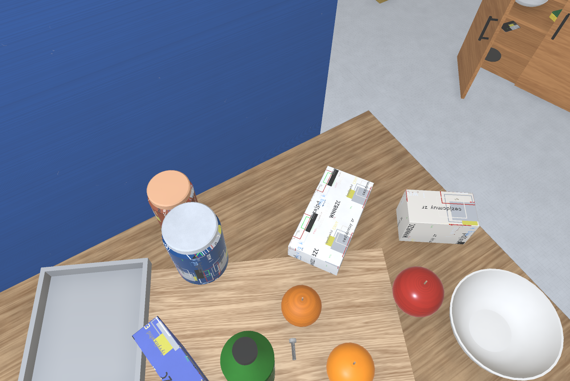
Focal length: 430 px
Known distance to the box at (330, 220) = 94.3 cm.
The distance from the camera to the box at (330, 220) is 94.3 cm.
